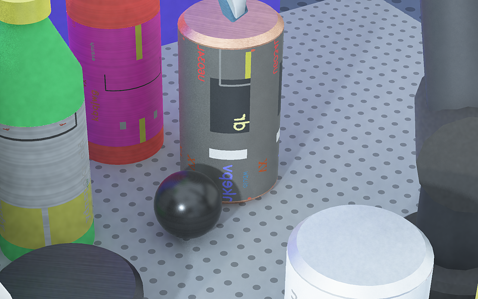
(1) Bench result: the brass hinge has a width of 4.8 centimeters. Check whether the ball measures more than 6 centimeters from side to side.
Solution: nope
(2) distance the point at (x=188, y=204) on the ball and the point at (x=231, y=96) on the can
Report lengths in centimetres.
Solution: 7.1 centimeters
